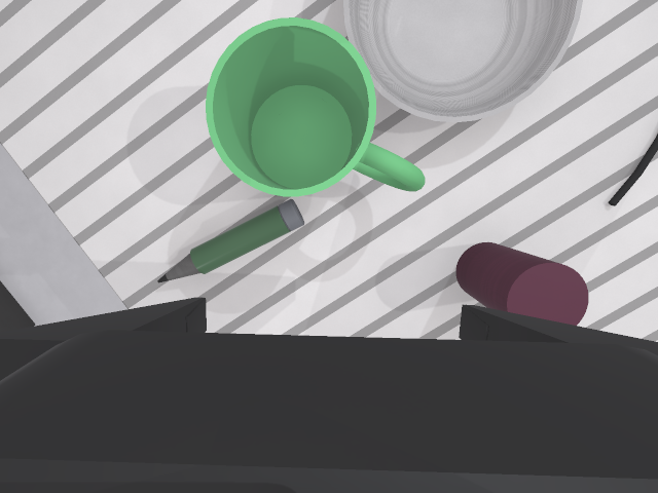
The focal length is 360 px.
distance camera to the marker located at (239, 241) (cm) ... 22
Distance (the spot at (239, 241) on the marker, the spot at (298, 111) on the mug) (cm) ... 9
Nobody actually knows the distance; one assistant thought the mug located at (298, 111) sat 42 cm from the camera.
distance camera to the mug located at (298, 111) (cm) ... 23
